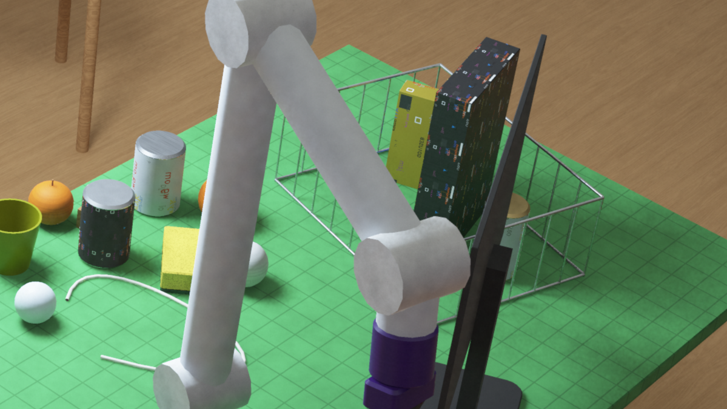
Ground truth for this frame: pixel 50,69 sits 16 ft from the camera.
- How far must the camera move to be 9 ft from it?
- 7 ft
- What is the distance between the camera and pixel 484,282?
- 8.7 ft
